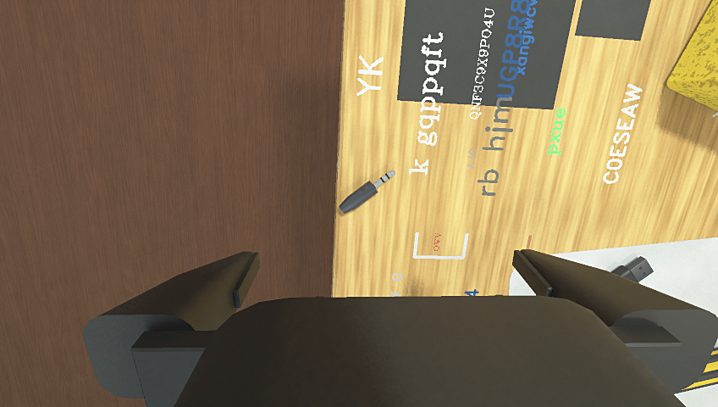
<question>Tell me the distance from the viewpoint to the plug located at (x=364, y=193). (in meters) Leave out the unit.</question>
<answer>0.198</answer>
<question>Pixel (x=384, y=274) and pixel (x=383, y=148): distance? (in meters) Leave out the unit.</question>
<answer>0.077</answer>
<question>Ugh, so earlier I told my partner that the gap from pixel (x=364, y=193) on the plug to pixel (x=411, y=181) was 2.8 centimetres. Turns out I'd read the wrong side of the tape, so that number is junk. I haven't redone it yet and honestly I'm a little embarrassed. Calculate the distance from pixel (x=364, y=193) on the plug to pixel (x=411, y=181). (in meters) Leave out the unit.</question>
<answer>0.029</answer>
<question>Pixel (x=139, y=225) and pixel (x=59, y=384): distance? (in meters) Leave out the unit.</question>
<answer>0.689</answer>
